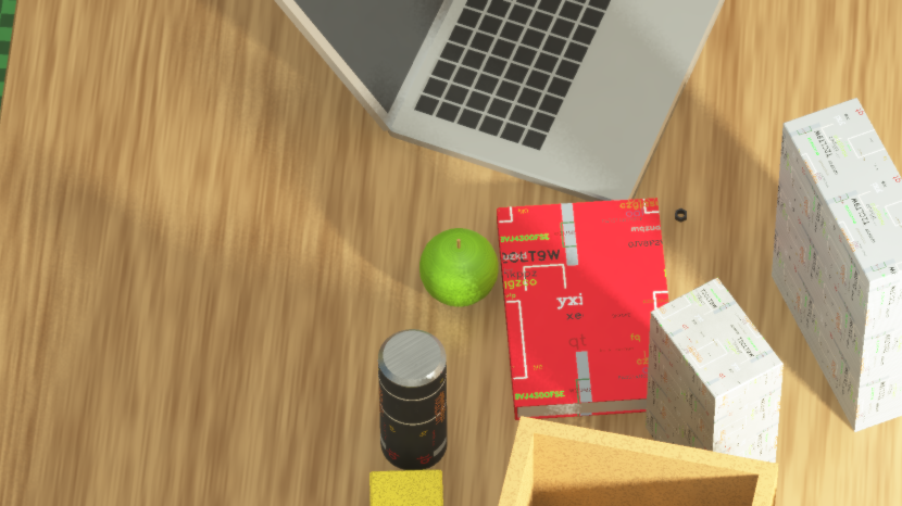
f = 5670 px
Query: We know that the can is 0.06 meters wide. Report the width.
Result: 0.06 meters
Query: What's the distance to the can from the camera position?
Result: 5.12 meters
